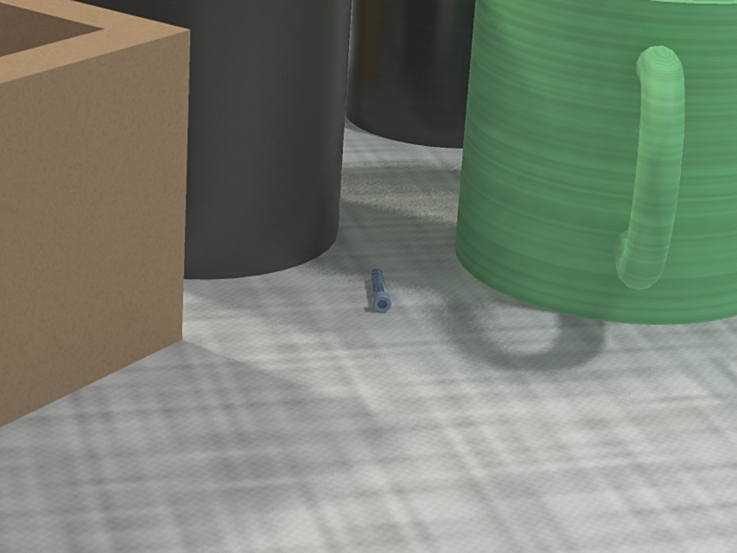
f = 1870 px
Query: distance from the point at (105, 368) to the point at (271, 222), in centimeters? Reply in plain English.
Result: Roughly 7.6 cm in a straight line.
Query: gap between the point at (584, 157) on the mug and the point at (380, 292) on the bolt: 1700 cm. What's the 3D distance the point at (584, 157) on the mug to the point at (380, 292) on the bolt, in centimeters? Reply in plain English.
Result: Roughly 6 cm. The 1700 cm figure must have the wrong number or unit.
